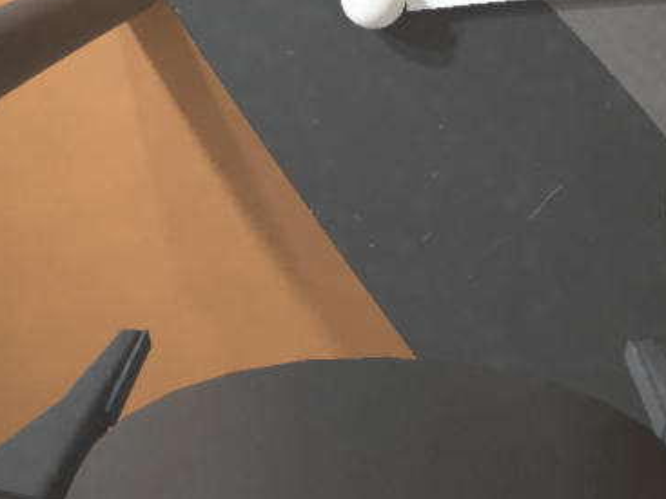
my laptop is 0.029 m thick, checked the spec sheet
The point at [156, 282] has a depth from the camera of 1.301 m.
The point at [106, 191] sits 1.207 m from the camera.
